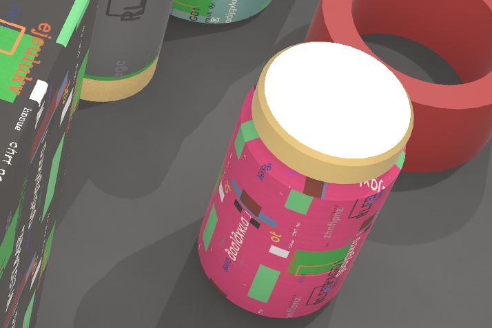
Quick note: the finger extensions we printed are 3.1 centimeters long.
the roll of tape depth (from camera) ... 67.5 centimeters
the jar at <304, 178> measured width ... 6.4 centimeters
